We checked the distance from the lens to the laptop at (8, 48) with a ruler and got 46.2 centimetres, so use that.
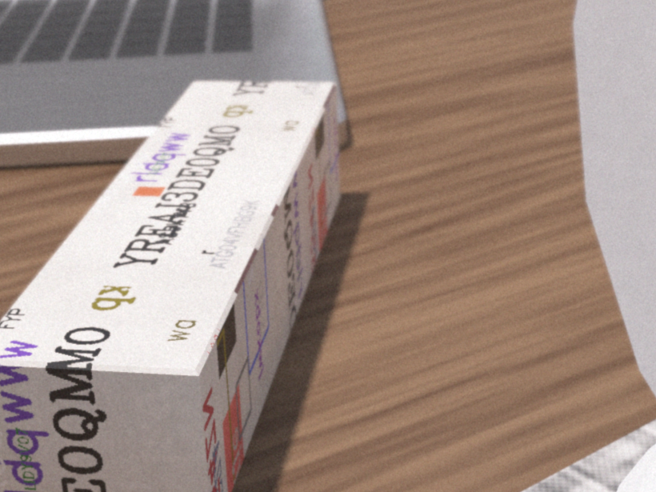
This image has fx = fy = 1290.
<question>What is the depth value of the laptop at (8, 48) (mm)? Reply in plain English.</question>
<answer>The camera is 462 millimeters from the laptop at (8, 48).</answer>
